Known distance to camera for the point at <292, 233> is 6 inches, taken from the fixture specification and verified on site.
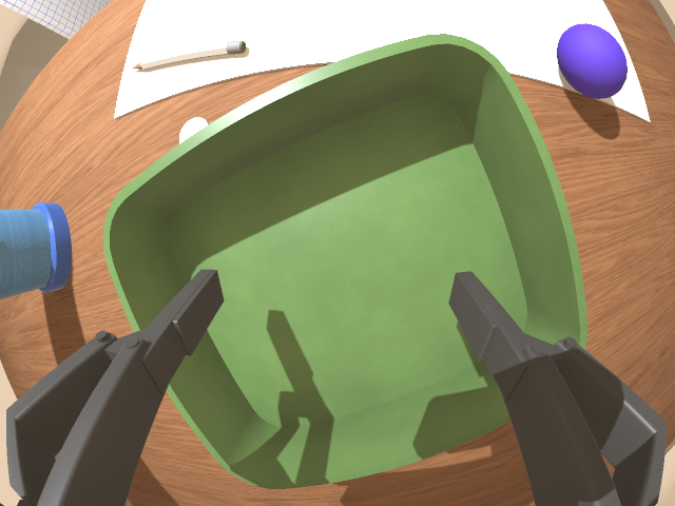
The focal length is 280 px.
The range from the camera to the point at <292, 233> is 6 inches.
